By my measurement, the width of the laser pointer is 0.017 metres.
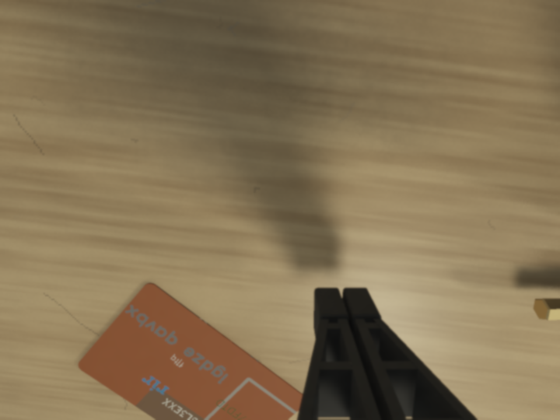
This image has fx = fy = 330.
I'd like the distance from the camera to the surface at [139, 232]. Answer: 0.126 metres, roughly.
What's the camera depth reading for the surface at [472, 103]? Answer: The camera is 0.112 metres from the surface at [472, 103].
